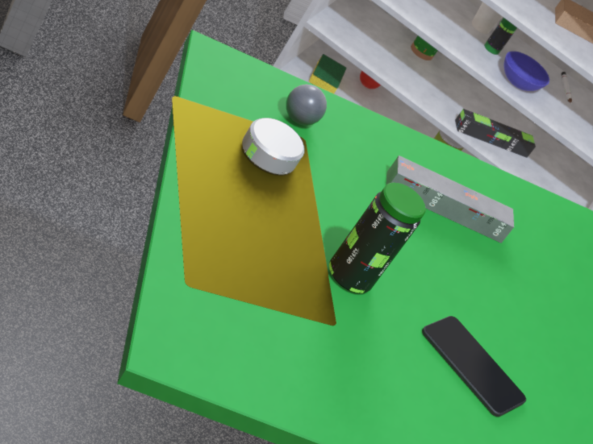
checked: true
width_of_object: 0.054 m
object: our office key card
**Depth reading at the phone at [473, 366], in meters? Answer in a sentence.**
It's 1.94 m away.

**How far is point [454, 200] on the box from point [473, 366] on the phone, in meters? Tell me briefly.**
Looks like 0.31 m.

